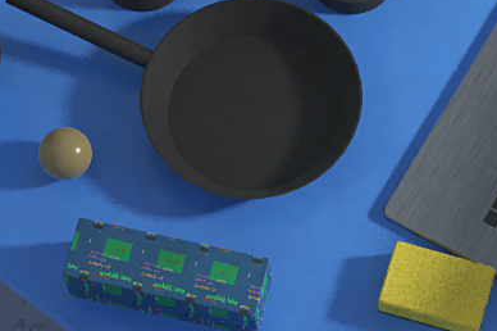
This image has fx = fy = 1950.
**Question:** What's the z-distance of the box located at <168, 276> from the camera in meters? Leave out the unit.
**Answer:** 1.99

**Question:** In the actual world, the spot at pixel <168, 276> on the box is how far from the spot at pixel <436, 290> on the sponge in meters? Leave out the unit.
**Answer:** 0.28

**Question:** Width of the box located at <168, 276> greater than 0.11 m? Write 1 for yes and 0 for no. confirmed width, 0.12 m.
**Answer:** 1

